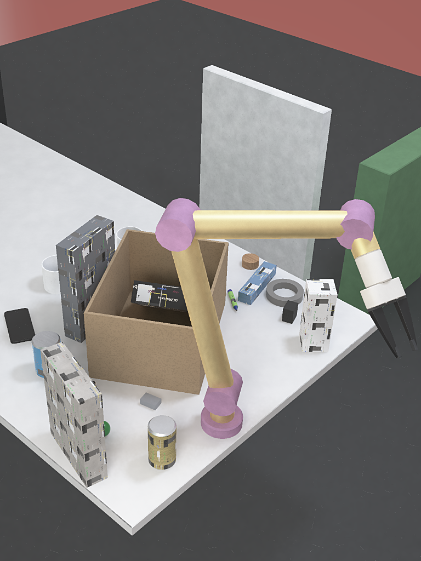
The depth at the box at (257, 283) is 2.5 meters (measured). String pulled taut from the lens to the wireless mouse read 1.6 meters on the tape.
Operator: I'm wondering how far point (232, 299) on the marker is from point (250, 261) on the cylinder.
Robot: Approx. 0.2 meters.
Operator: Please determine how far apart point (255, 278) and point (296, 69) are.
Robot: Approx. 4.5 meters.
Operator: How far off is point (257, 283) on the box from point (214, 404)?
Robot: Approx. 0.6 meters.
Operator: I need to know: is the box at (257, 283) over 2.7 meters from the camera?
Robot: No.
